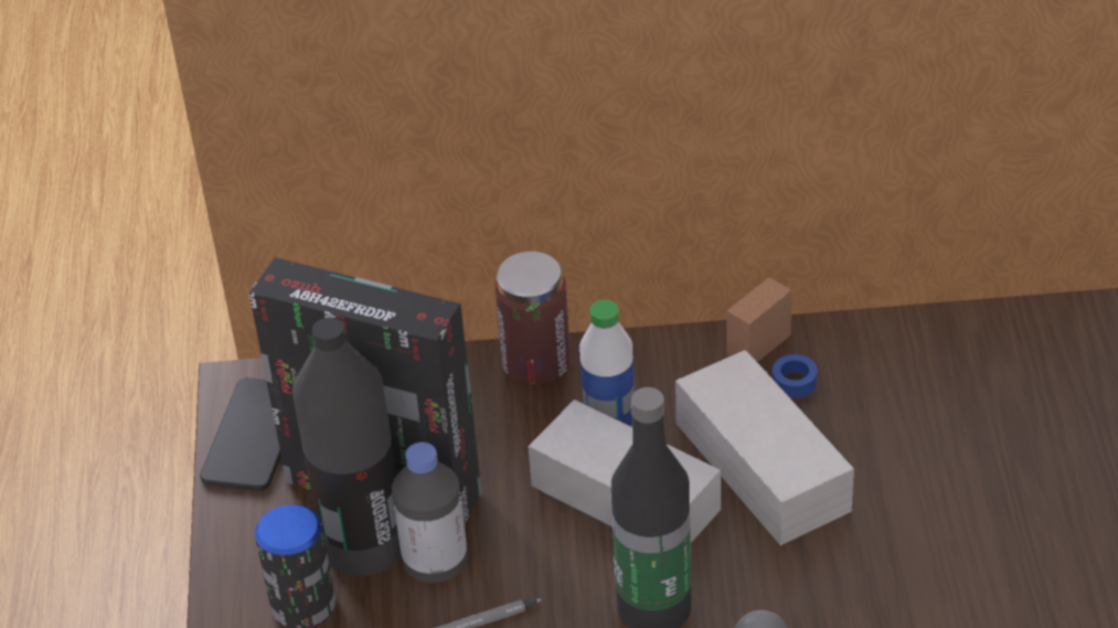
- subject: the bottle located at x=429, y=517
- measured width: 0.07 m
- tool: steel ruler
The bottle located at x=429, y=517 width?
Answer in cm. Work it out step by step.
Real size = 7.0 cm (your figure)
So the width is 7.0 cm.
